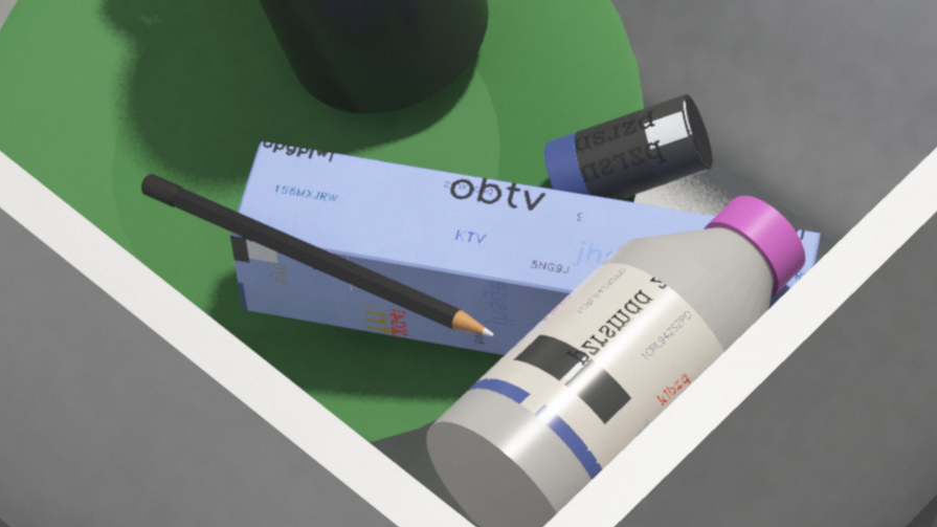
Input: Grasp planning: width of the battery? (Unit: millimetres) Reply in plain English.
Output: Close to 25 millimeters.
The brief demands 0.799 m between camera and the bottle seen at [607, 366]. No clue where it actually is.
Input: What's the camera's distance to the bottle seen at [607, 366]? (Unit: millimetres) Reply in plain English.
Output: 847 millimeters or so.
